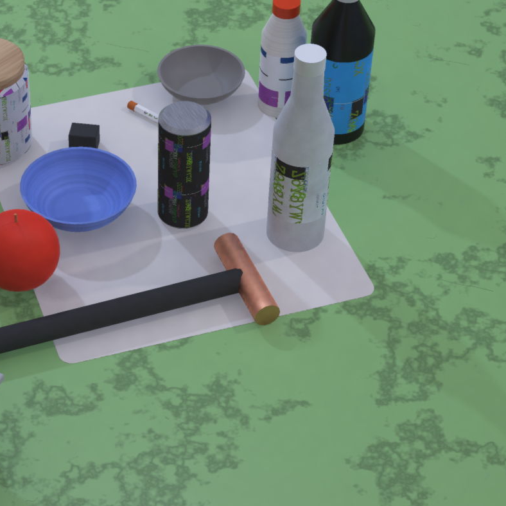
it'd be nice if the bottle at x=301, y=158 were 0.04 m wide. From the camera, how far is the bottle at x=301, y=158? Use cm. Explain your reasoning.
Physical size ~ 5.8 cm
Edges: (272, 145), (332, 150)
Apparent size = sqrt((332 - 272)**2 + (150 - 145)**2) = 60 px
Focal length ~ 1670 px
Distance = focal length * physical size / apparent size = 1670 * 5.8 / 60 = 161.4 cm
